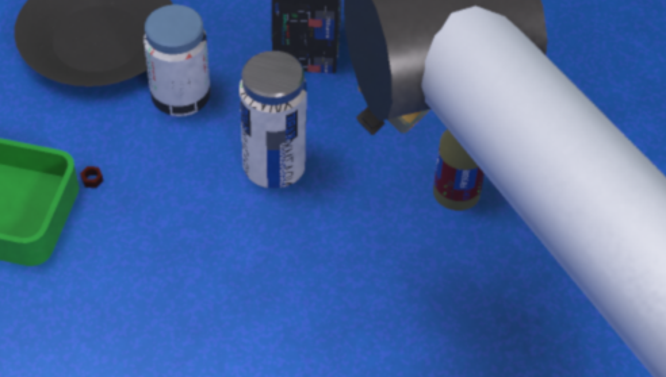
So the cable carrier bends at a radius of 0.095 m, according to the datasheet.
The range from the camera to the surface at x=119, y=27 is 1.387 m.
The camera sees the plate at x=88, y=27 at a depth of 1.386 m.
